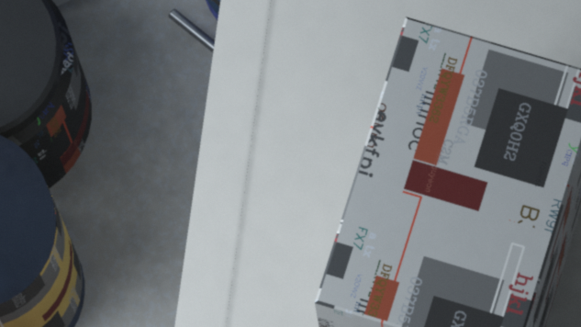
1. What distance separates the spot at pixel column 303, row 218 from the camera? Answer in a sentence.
Seen from the camera, the spot at pixel column 303, row 218 lies at a depth of 1.42m.
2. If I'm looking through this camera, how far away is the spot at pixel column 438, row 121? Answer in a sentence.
Relative to the camera, the spot at pixel column 438, row 121 sits at a depth of 1.25m.
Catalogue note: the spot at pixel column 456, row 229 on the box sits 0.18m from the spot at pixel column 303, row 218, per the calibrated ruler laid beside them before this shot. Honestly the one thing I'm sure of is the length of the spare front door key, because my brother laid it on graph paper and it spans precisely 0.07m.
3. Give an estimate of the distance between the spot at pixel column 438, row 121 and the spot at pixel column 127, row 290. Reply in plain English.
Straight-line distance, the spot at pixel column 438, row 121 to the spot at pixel column 127, row 290: 0.55m.
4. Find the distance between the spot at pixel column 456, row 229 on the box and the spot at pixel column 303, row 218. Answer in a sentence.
The spot at pixel column 456, row 229 on the box and the spot at pixel column 303, row 218 are 0.18m apart.
